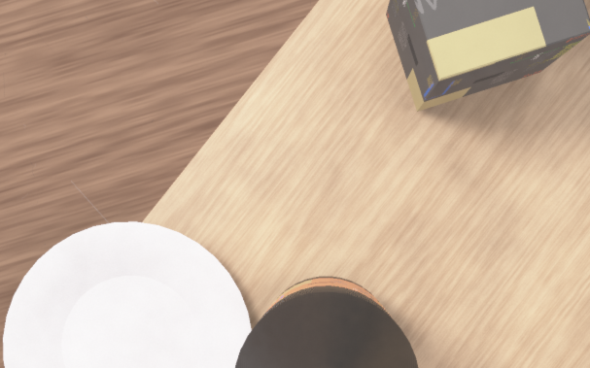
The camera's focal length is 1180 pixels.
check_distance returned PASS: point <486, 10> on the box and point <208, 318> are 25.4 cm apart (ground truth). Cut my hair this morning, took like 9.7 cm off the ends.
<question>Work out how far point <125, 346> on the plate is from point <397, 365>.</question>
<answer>Around 26.7 cm</answer>
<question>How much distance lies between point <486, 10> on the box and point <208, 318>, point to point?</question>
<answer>25.4 cm</answer>
